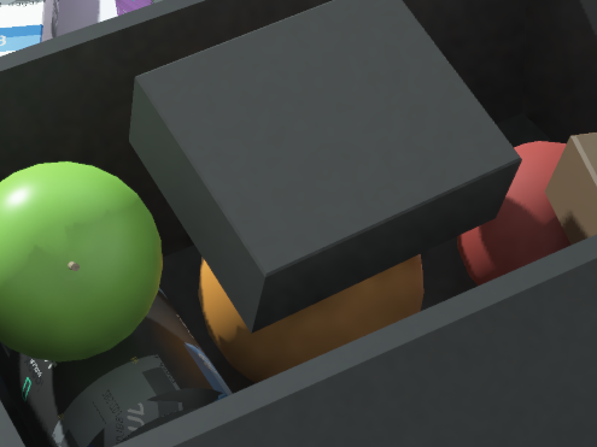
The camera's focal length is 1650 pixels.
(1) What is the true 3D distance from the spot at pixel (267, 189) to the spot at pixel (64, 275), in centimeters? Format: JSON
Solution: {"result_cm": 7}
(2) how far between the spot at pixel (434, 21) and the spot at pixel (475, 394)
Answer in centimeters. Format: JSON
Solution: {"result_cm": 21.7}
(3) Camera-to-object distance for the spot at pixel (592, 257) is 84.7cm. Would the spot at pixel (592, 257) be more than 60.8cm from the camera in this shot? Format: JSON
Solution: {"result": true}
